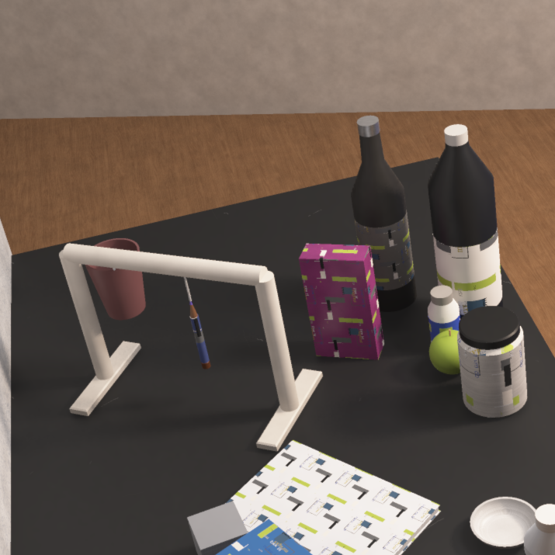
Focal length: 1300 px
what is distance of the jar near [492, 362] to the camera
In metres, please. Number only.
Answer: 1.65
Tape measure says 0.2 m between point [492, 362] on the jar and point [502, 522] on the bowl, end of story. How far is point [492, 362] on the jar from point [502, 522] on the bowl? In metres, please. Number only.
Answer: 0.2
